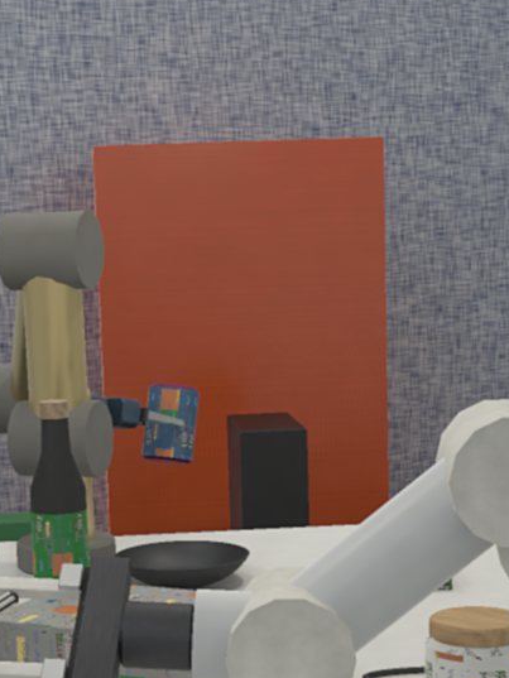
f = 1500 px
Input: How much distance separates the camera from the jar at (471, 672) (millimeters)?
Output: 1151 mm.
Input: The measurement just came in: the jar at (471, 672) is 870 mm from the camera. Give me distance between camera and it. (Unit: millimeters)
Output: 870 mm.
